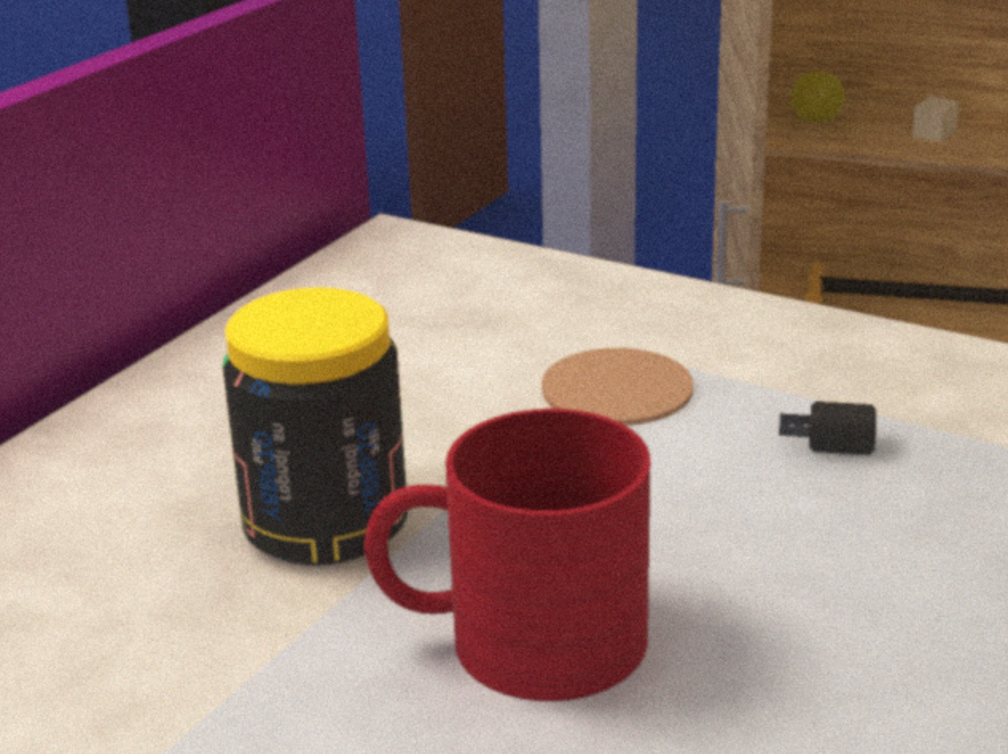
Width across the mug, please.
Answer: 12.3 cm
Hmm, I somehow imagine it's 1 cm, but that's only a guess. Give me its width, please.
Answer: 12.3 cm
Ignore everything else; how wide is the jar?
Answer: 8 cm
